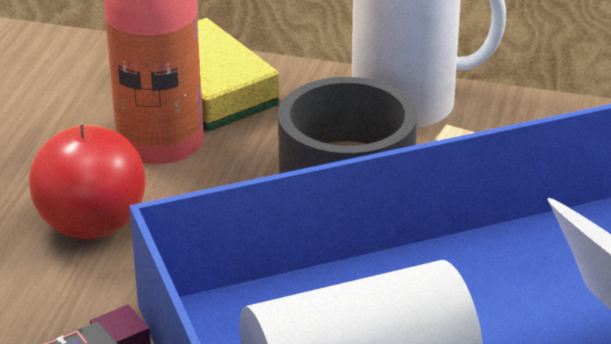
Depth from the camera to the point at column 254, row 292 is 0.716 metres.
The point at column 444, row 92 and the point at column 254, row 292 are 0.181 metres apart.
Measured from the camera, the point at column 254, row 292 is 0.716 metres away.
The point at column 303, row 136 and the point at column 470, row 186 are 0.087 metres apart.
